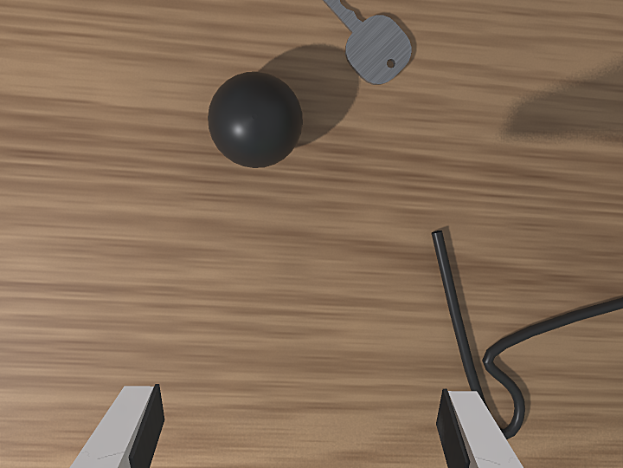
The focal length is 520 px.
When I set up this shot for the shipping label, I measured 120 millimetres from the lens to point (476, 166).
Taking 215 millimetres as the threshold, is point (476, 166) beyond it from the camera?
No.
